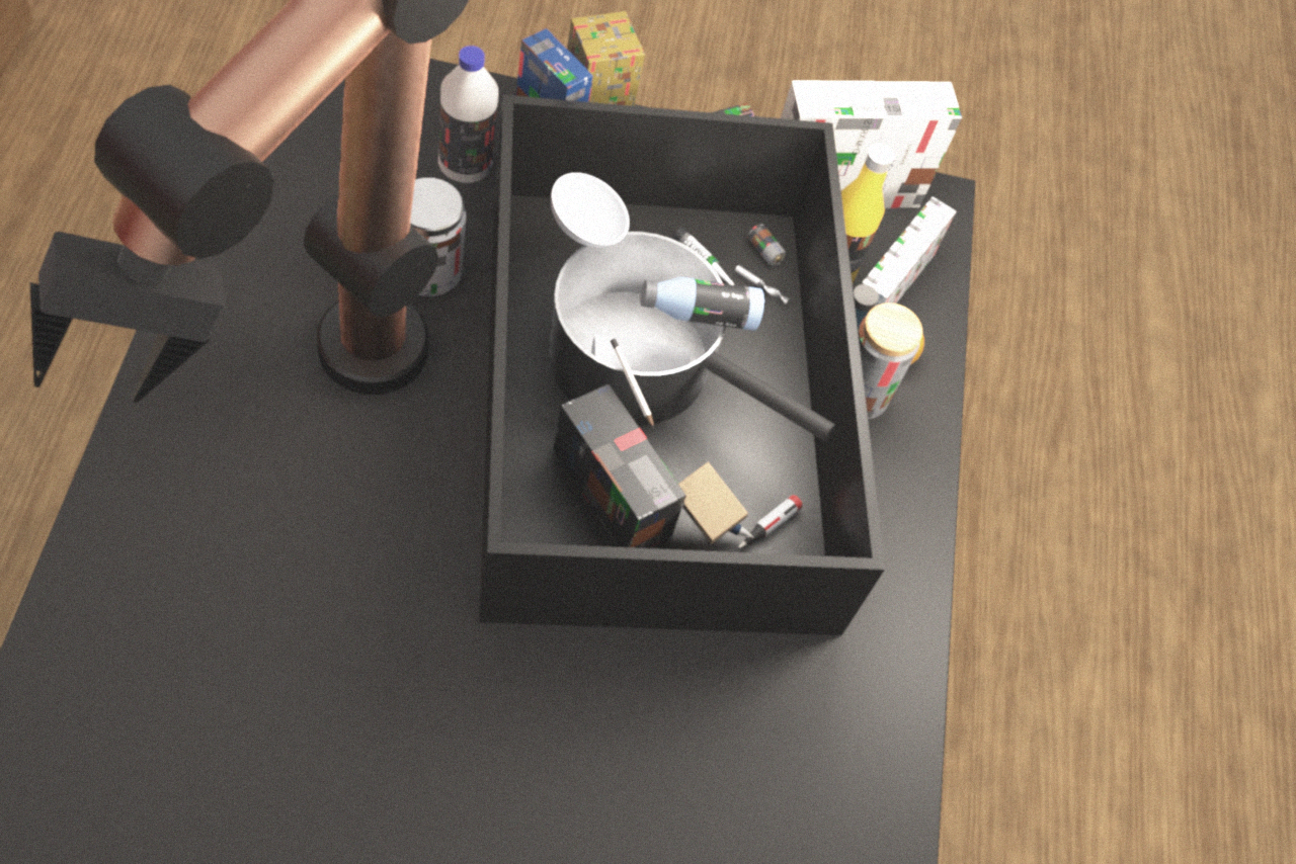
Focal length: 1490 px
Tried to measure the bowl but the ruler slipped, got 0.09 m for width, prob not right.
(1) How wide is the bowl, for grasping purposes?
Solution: 0.1 m.
